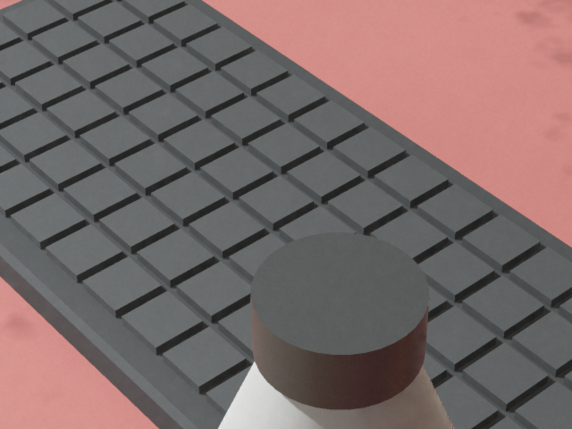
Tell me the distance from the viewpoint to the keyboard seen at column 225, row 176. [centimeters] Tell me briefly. About 47.6 cm from the camera.
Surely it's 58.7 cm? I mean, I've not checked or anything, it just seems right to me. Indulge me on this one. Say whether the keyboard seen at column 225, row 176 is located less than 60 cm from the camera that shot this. yes
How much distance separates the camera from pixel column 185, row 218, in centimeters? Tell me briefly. About 46.2 cm.
